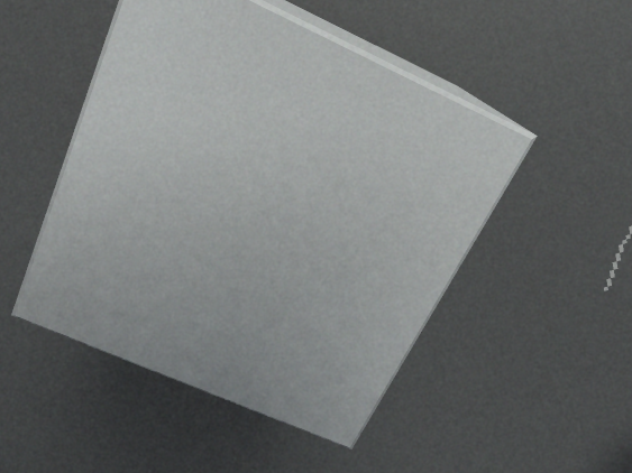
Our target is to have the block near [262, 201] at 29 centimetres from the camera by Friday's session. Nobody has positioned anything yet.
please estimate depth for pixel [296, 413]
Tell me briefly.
Depth: 6.2 centimetres.
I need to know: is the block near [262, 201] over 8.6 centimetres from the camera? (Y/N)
N.
